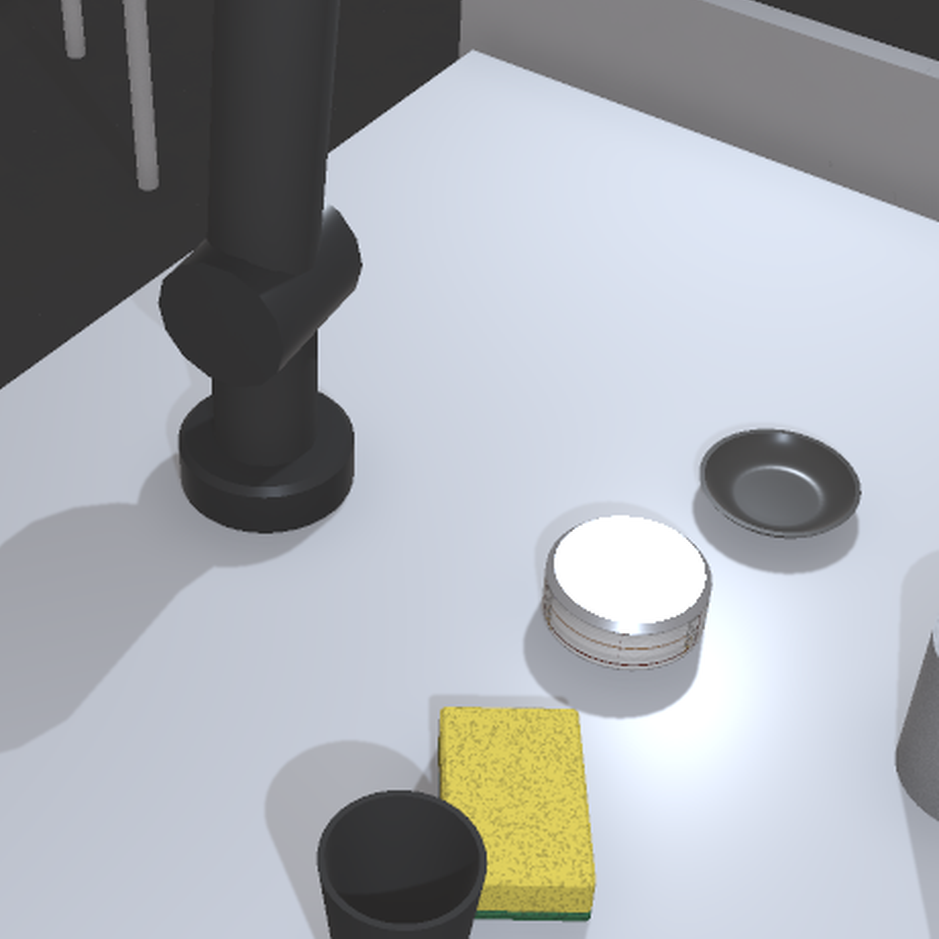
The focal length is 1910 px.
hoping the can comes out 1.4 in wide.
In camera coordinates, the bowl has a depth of 42.1 in.
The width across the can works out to 3.2 in.
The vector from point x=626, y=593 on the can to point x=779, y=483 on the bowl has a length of 6.2 in.
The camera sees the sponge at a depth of 34.4 in.
